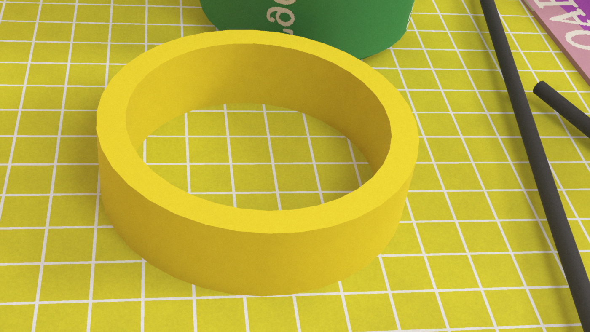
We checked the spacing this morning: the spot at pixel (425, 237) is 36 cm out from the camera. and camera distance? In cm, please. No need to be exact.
36 cm
